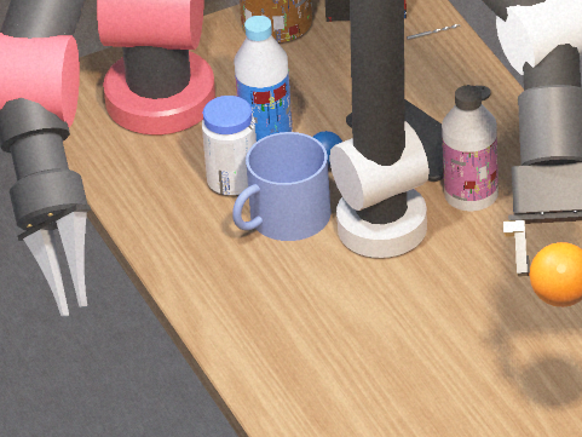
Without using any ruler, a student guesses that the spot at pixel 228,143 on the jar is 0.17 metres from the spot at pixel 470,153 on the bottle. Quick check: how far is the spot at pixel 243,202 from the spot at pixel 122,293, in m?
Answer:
~1.21 metres
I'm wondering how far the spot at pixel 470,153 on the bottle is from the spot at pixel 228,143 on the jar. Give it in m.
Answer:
~0.28 metres
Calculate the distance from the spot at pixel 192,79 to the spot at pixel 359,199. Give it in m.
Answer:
~0.35 metres
